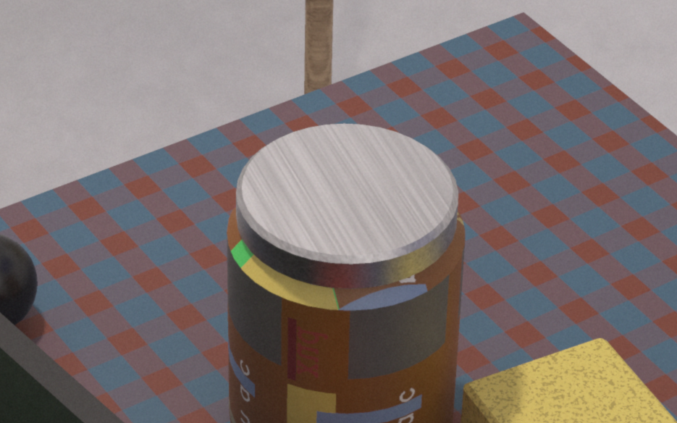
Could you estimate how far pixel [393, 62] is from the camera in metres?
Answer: 1.116 m
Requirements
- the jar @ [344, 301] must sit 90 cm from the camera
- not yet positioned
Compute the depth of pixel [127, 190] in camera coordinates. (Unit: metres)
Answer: 1.04 m
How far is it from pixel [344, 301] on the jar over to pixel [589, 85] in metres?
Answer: 0.297 m
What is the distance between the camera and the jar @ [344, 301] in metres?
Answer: 0.843 m
